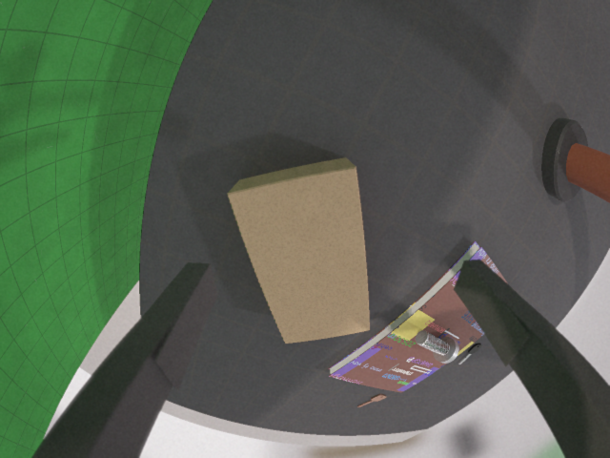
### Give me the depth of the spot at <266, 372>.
26.5 centimeters

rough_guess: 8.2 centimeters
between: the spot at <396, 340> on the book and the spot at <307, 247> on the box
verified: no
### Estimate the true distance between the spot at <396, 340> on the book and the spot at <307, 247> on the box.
16.3 centimeters

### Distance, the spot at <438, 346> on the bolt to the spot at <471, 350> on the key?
14.2 centimeters

